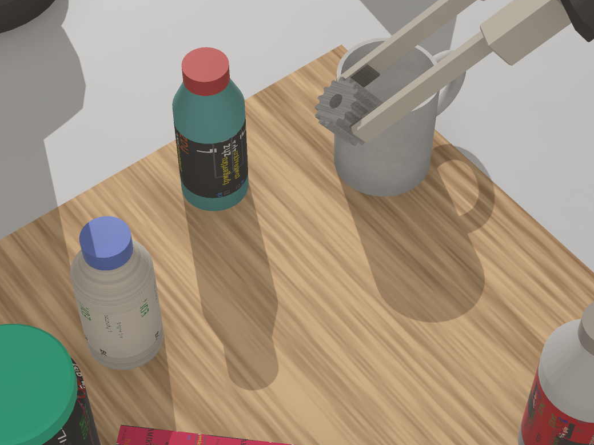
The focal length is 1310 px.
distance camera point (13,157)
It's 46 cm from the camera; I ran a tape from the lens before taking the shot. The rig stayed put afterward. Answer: 46 cm.
